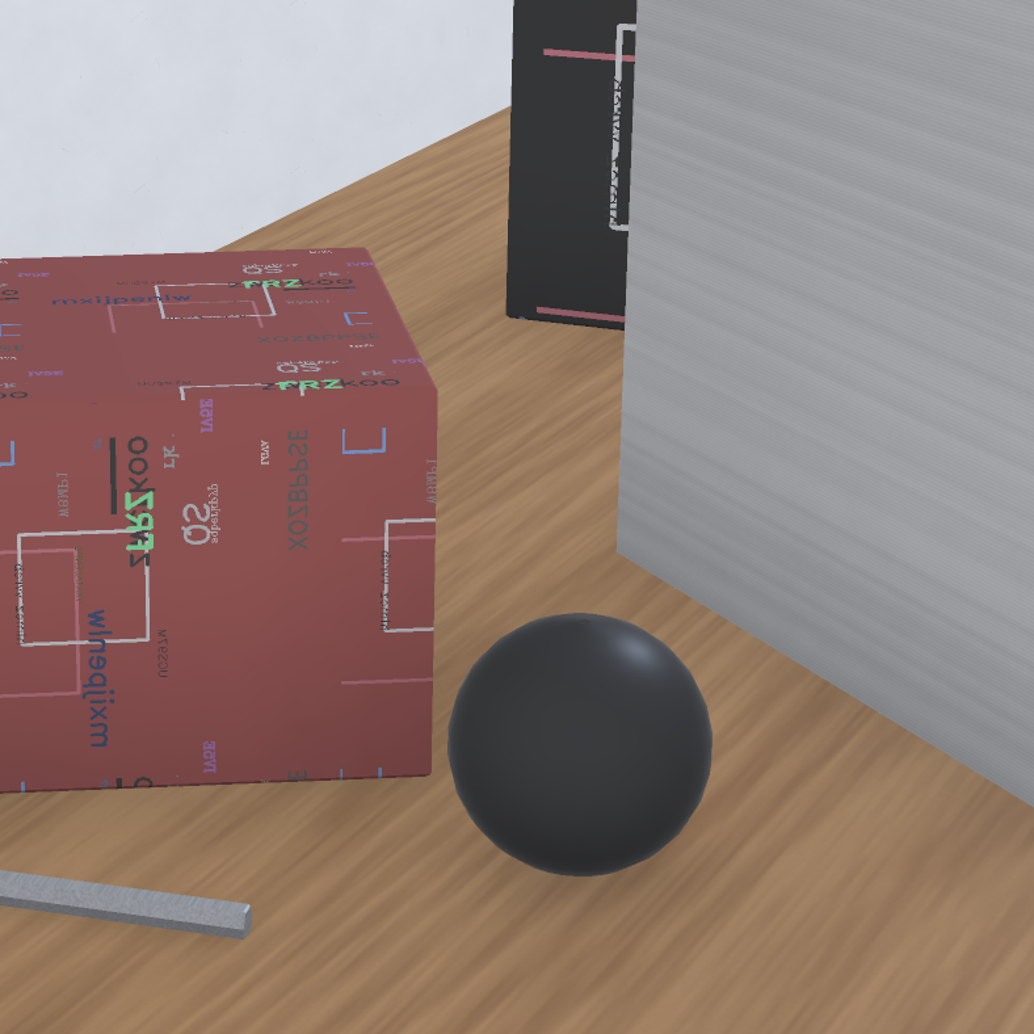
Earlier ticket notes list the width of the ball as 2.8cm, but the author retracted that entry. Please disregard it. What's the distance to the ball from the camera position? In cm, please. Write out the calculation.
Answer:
True size ≈ 3.9 cm
Edge pixels: (448, 744), (711, 744)
Size in pixels = 711 - 448 = 263 px
Focal length ≈ 3190 px
Depth = focal length × true size / size in pixels = 3190 × 3.9 / 263 = 47.3 cm
